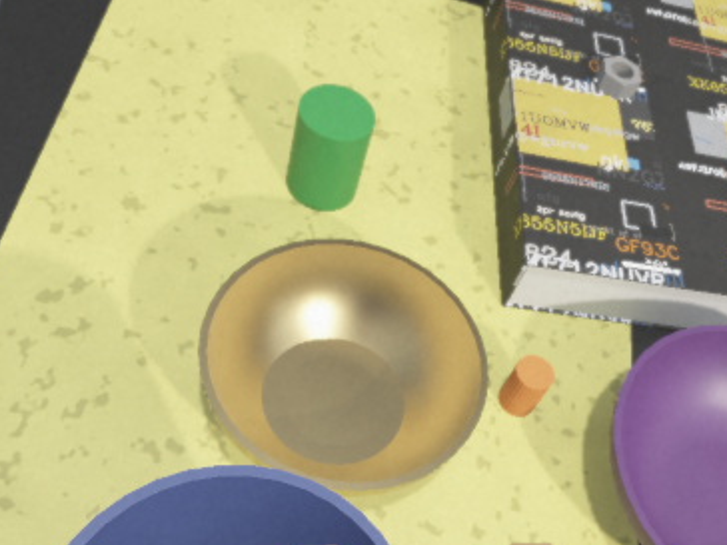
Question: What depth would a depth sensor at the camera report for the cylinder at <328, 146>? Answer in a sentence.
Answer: That's 38 cm.

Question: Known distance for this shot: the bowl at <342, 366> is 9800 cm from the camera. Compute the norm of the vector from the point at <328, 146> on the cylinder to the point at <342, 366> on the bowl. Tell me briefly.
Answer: ~9.1 cm

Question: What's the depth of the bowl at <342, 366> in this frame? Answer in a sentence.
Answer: It looks closer to 36.3 cm, so I'd double-check that 9800 cm.

